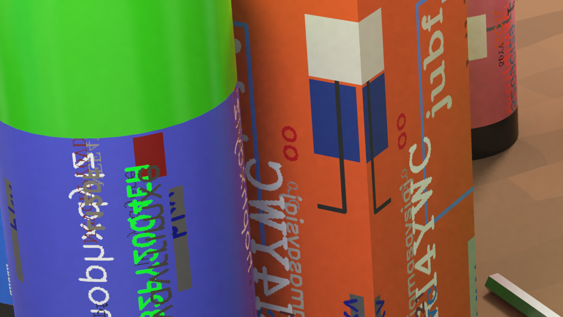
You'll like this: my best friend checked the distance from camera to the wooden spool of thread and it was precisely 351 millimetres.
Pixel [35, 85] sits 655 millimetres from the camera.
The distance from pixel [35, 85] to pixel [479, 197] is 333 millimetres.
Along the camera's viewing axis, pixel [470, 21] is 956 millimetres out.
